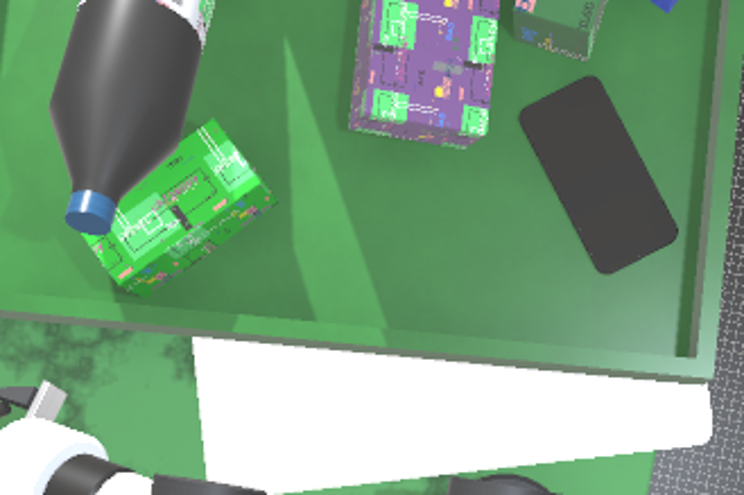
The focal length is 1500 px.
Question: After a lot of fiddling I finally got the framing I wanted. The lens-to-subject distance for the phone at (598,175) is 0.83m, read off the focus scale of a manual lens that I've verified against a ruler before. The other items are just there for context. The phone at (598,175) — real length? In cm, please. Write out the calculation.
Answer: Distance ~ 83.0 cm, as given
Opposite edges: (555, 94), (642, 258)
Span in pixels = sqrt((642 - 555)**2 + (258 - 94)**2) = 186 px
True span = distance * span in pixels / focal length = 83.0 * 186 / 1500 = 10.3 cm
